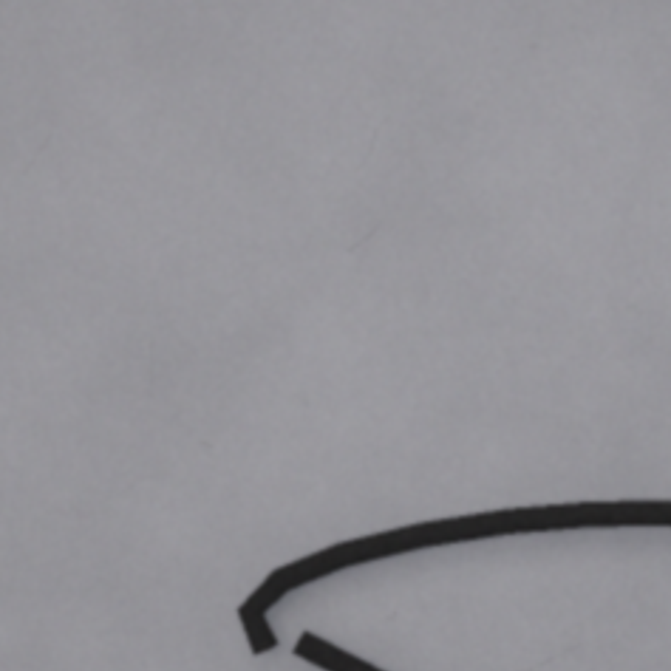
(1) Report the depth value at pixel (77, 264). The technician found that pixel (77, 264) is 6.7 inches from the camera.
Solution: From what you told me, 6.7 inches.
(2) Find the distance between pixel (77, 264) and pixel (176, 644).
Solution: Straight line: 3.1 inches.
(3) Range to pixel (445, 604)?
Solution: 5.6 inches.
